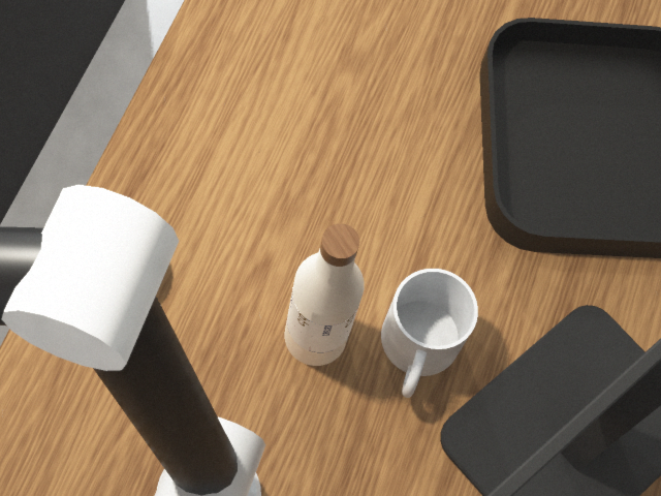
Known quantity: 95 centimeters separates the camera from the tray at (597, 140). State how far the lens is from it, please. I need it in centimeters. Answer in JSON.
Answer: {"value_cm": 95}
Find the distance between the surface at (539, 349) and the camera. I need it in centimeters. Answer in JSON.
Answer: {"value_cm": 87.2}
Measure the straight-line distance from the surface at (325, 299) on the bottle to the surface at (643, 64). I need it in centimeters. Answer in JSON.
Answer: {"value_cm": 38.6}
